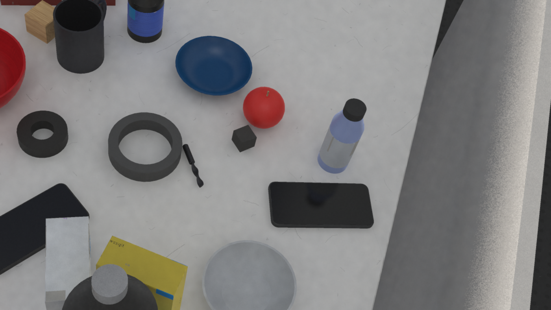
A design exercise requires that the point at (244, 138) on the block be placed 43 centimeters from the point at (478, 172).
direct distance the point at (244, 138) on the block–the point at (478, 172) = 34 centimeters
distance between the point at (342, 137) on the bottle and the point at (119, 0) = 45.7 centimeters
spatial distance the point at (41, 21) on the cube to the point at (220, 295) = 49.7 centimeters
